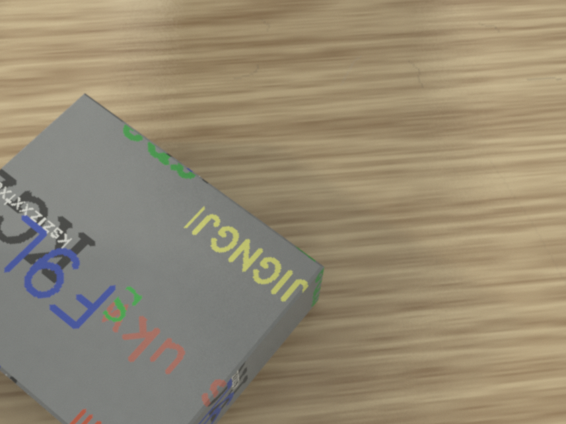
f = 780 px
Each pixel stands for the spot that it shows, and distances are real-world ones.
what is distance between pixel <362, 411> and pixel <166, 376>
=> It comes to 59 mm.
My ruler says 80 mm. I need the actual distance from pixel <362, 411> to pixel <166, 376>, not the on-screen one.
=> I get 80 mm.
